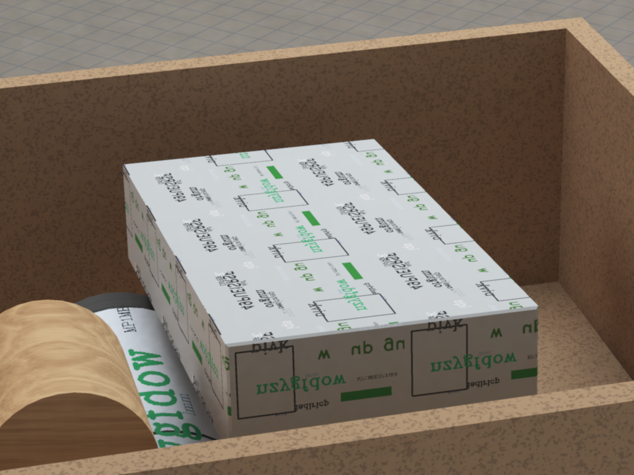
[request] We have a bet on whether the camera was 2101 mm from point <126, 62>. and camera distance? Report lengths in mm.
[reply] 3322 mm.
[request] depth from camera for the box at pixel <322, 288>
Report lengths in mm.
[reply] 674 mm.
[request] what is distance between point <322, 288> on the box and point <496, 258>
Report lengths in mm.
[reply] 249 mm.
